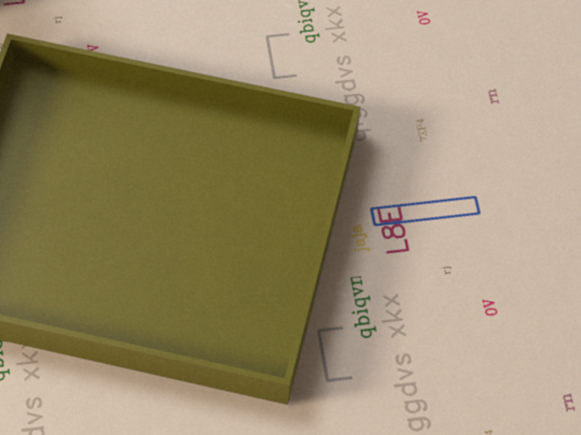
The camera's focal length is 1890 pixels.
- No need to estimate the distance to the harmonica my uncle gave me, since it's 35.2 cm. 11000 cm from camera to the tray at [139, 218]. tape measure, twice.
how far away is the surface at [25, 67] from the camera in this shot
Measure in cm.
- 93.7 cm
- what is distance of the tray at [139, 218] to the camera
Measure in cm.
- That 11000 cm doesn't fit this picture. I'd estimate 89.5 cm.
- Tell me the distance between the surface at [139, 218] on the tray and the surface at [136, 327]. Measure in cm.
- 5.8 cm
